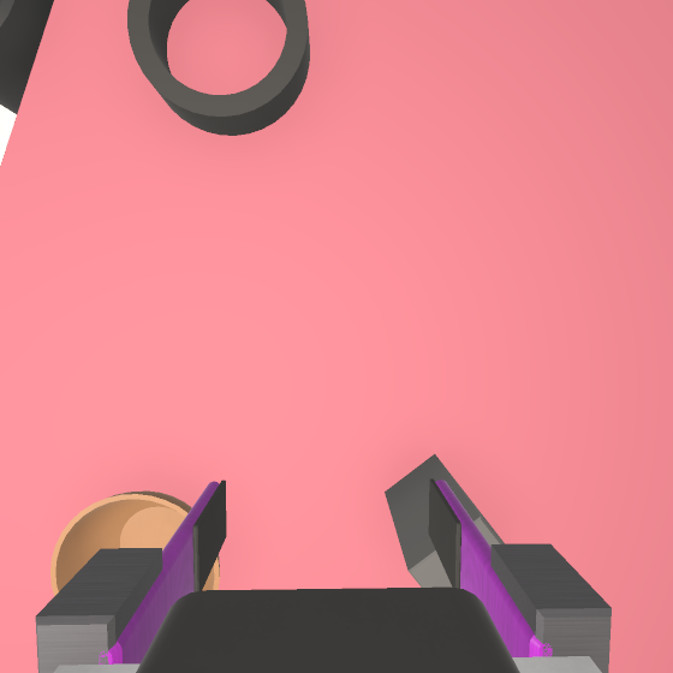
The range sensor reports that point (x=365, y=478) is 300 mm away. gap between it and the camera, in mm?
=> From what you told me, 300 mm.
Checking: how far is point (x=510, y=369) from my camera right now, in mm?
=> 296 mm.
